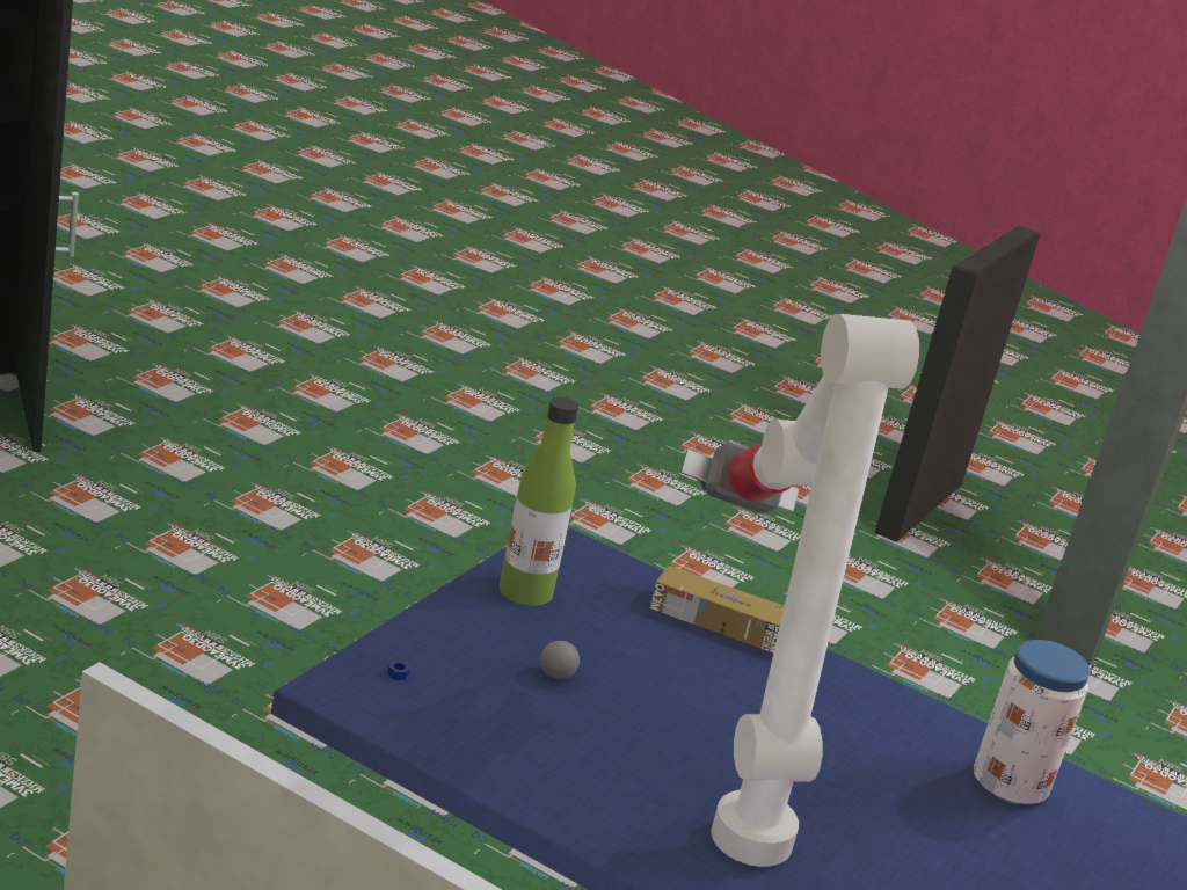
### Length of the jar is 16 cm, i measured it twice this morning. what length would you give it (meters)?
0.16m

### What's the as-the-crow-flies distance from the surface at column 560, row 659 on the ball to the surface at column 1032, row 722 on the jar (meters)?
about 0.46m

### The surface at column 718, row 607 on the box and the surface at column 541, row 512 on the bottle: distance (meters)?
about 0.22m

